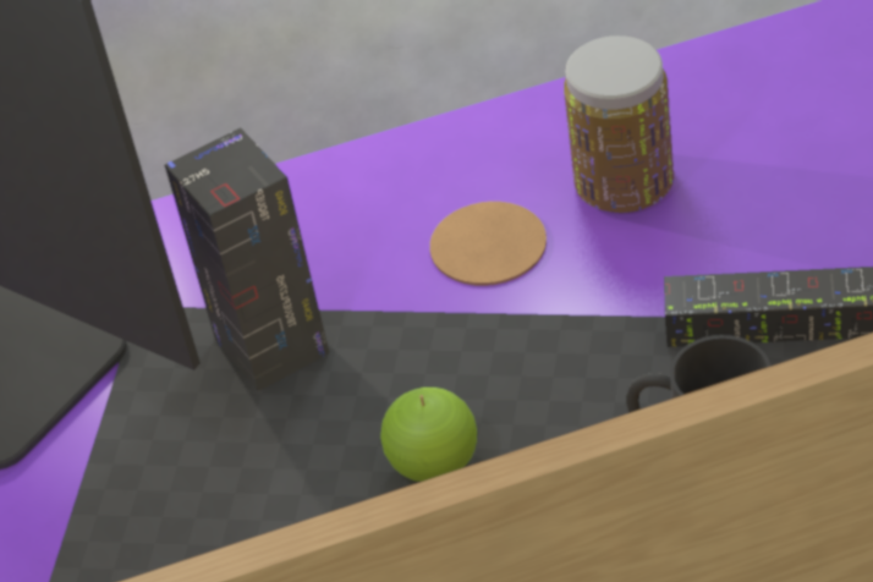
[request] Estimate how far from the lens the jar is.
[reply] Approximately 1.86 m.
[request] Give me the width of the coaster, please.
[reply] Approximately 0.1 m.
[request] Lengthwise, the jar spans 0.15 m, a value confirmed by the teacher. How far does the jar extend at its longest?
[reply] 0.15 m.
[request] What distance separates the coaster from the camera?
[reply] Approximately 1.97 m.
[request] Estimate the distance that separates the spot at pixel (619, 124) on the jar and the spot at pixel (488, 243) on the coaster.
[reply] Approximately 0.16 m.
